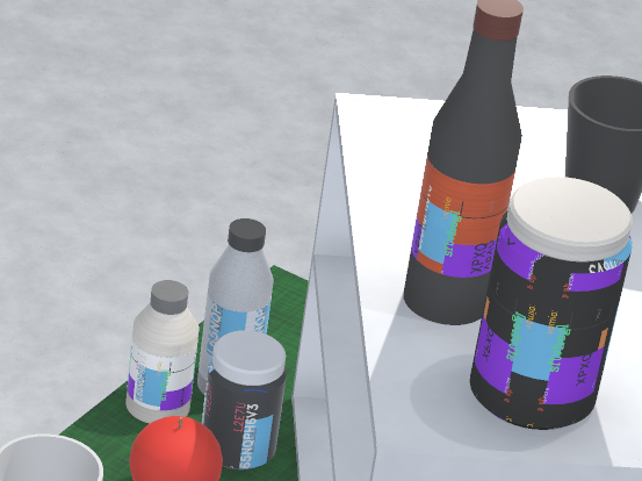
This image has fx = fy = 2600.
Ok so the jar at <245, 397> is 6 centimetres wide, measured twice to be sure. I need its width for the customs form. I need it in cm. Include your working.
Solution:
Actual span ~ 6.0 cm (from the question)
Answer: 6.0 cm
